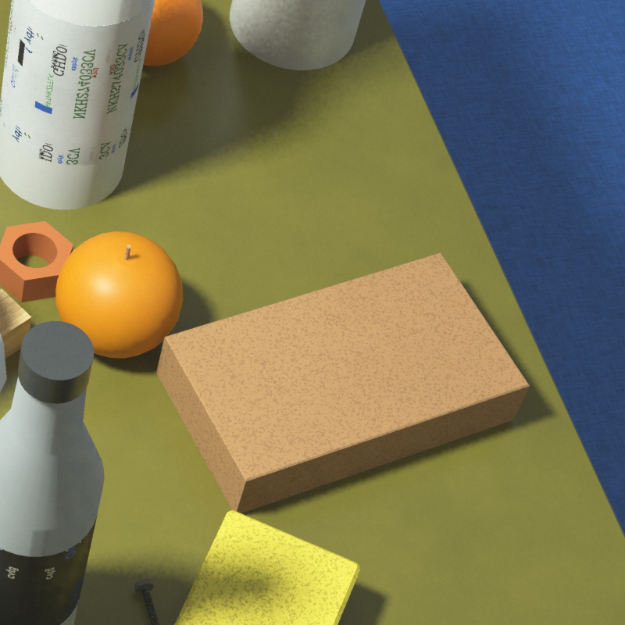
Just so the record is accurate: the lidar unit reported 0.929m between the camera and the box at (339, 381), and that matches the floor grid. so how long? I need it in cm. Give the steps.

Distance ≈ 92.9 cm (as stated)
Edge pixels: (188, 430), (490, 326)
Span in the image = √((490 - 188)² + (430 - 326)²) = 319 px
Focal length ≈ 2090 px
Physical span = distance × span in the image / focal length = 92.9 × 319 / 2090 = 14.2 cm
